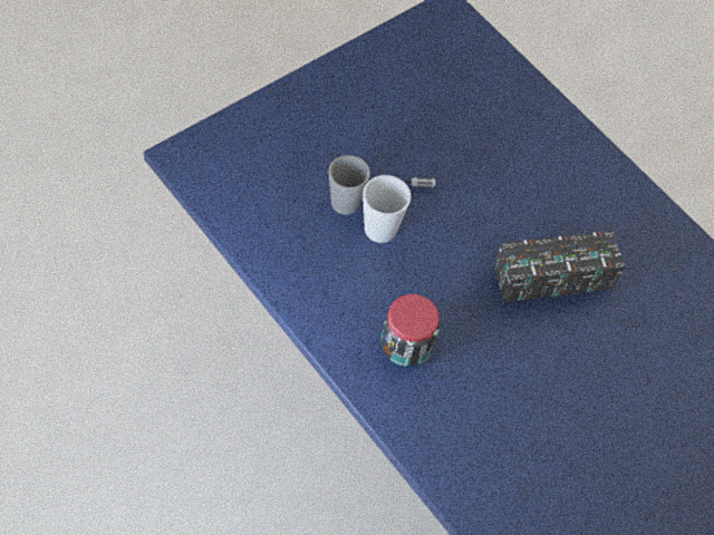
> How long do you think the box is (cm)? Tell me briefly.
Maybe 20 cm.
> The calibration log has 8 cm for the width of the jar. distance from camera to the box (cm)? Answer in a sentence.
That's 189 cm.
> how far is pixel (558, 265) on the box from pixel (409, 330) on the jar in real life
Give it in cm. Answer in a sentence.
I get 28 cm.
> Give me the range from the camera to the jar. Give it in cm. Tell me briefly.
178 cm from the camera.
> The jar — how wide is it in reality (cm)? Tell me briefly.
8 cm
